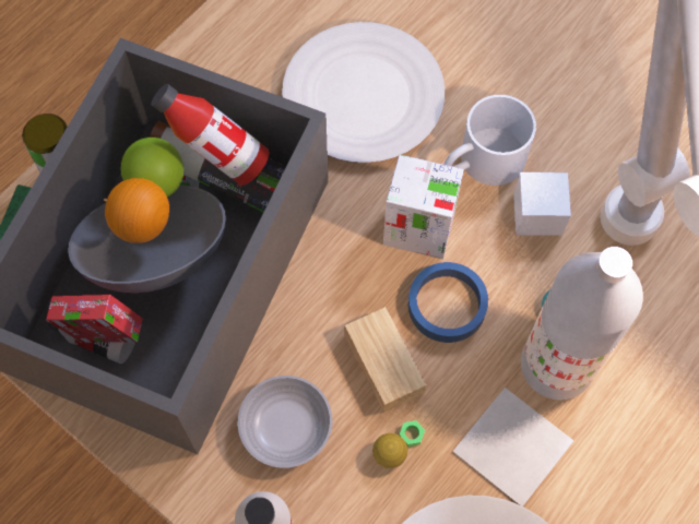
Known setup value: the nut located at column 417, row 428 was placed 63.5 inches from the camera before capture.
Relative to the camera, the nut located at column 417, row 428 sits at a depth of 63.5 inches.
